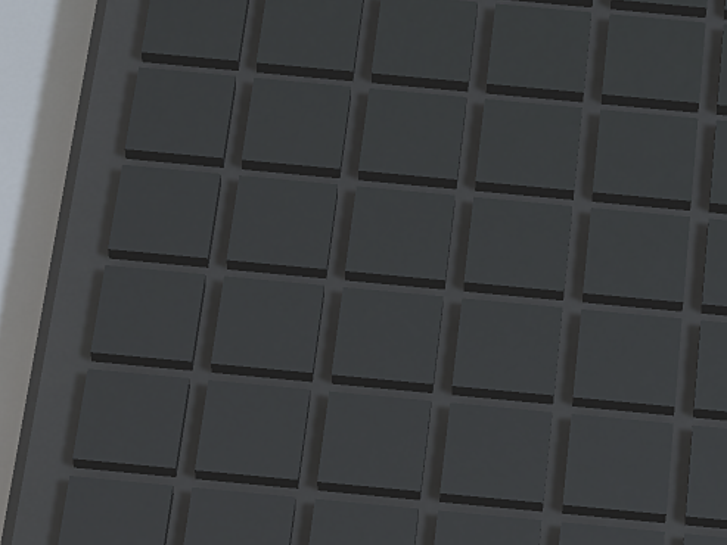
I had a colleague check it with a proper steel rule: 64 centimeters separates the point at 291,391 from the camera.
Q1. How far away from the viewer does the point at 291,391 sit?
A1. 64 centimeters

